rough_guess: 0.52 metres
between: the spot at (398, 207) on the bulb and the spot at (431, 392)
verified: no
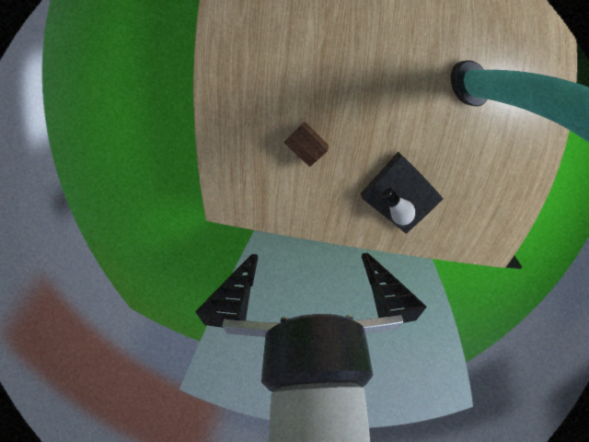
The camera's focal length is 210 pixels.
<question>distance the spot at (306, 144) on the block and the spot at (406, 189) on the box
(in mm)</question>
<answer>~206 millimeters</answer>
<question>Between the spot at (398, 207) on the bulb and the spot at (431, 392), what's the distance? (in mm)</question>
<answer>~659 millimeters</answer>
